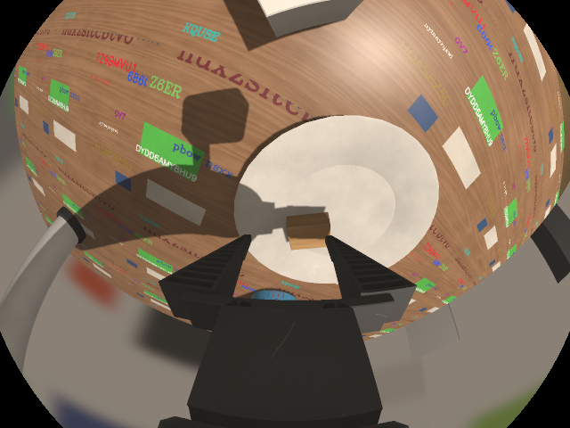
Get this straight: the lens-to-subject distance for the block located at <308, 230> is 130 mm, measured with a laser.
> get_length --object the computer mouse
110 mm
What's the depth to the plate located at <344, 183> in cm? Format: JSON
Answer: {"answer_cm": 11.9}
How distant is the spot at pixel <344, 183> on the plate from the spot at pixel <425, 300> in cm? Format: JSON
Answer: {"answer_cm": 30.7}
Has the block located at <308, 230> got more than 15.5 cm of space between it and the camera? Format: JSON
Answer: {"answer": false}
